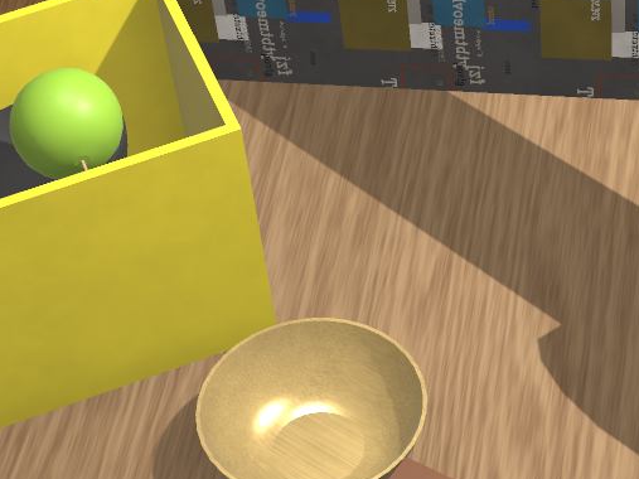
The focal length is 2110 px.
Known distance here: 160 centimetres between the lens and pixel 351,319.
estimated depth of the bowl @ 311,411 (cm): 154
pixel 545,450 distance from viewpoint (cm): 150
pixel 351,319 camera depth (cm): 160
